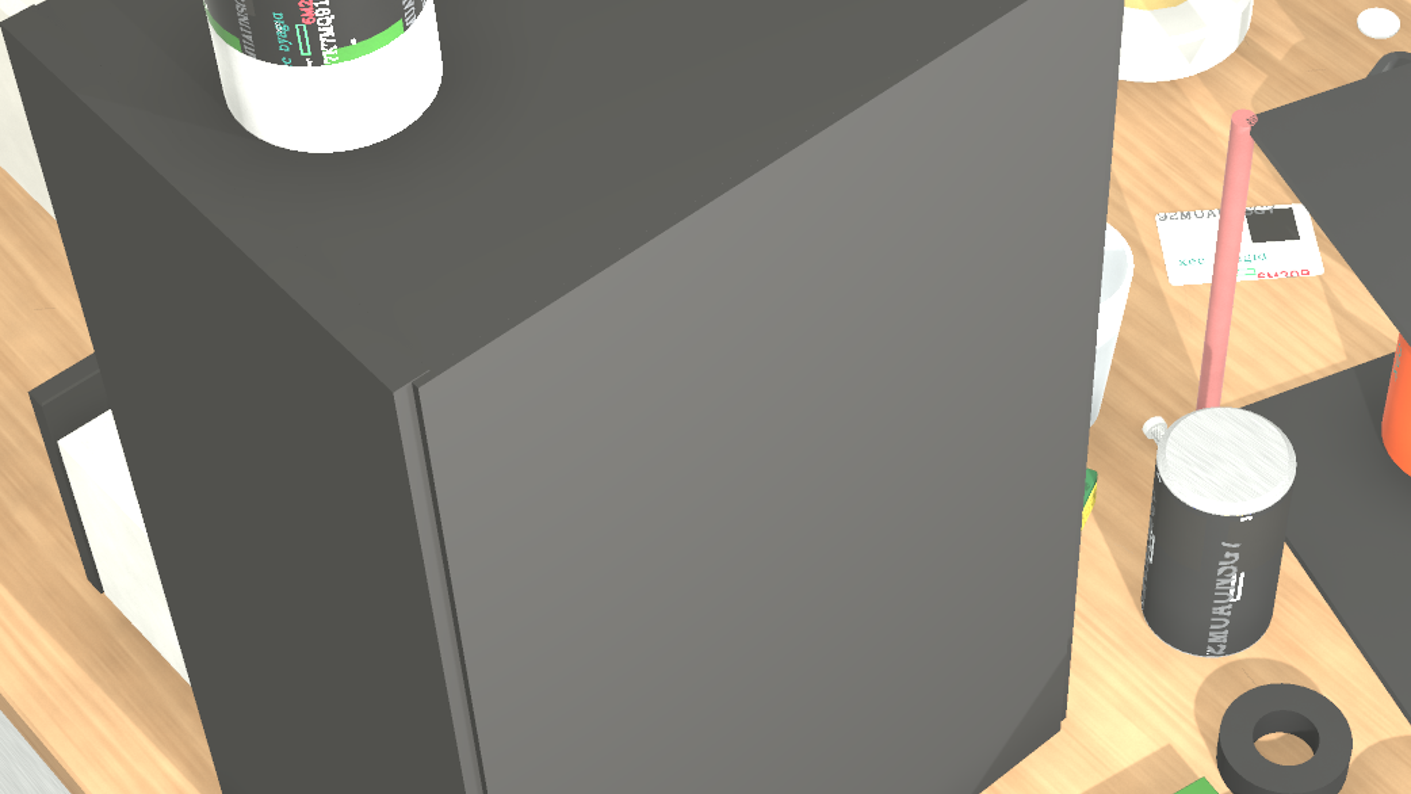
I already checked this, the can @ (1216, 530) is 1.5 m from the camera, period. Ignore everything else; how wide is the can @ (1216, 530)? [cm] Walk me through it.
Distance from the camera = 150.0 cm (your figure)
Edges: (1150, 524), (1283, 540)
Apparent size = sqrt((1283 - 1150)^2 + (540 - 524)^2) = 134 px
Focal length: about 3110 px
Physical size = distance from the camera * apparent size / focal length = 150.0 * 134 / 3110 = 6.5 cm
